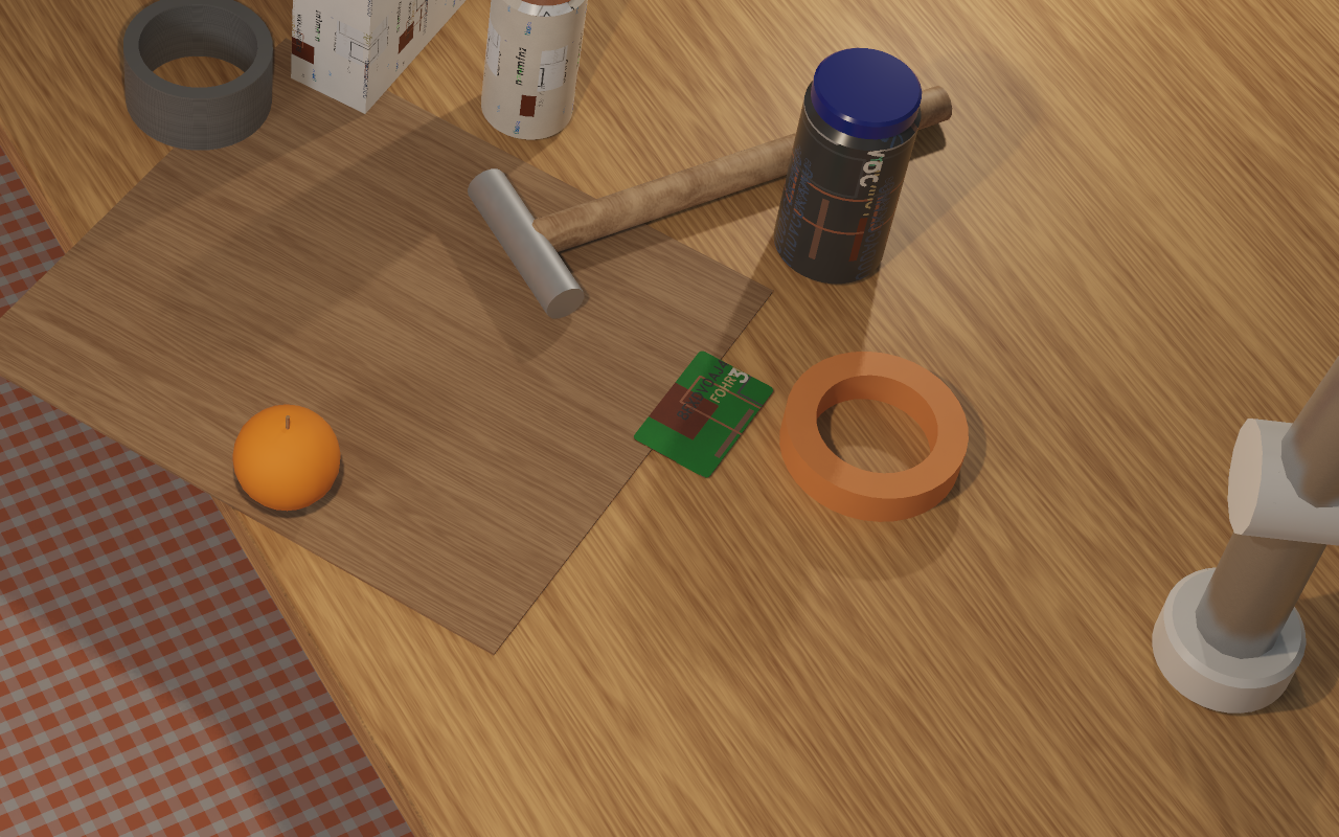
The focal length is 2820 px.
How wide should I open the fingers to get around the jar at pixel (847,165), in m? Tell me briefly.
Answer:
0.07 m
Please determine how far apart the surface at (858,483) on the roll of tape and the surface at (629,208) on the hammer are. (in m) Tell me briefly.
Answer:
Looks like 0.25 m.
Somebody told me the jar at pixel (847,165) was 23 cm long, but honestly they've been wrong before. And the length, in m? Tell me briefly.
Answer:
Maybe 0.16 m.
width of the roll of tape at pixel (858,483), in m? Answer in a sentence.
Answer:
I'd estimate 0.11 m.
